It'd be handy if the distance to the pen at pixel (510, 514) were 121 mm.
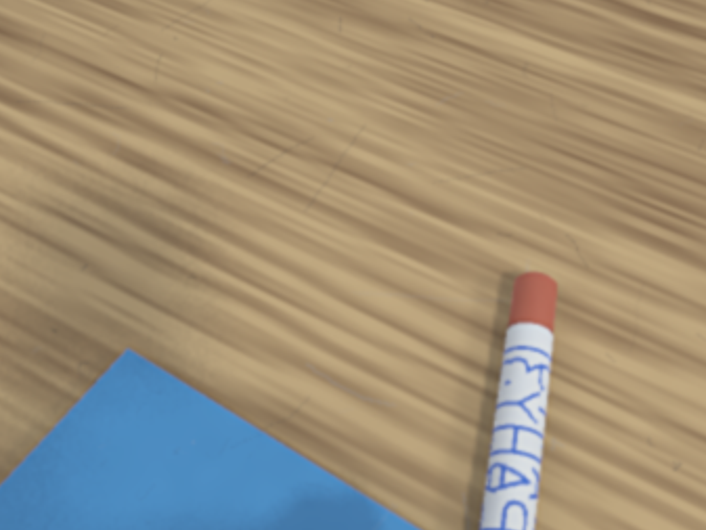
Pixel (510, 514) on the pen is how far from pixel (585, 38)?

152 mm

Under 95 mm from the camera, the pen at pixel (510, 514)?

Nope

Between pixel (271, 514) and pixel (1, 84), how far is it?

157 mm

